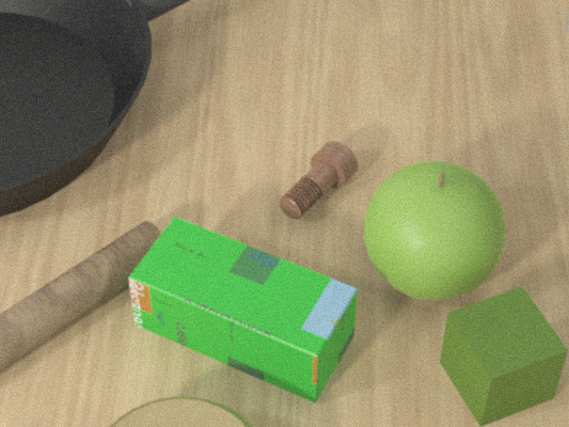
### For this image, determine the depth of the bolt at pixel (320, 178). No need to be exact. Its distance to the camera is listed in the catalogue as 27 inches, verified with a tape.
27 inches

